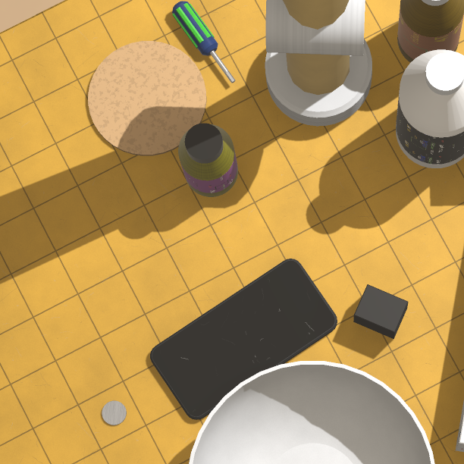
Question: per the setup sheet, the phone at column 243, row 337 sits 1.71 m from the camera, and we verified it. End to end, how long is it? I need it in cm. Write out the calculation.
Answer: Depth = 171.0 cm (from the question)
Endpoints: (169, 388), (318, 289)
Size in the image = sqrt((318 - 169)**2 + (388 - 289)**2) = 179 px
Focal length ~ 2080 px
True size = depth * size in the image / focal length = 171.0 * 179 / 2080 = 14.7 cm
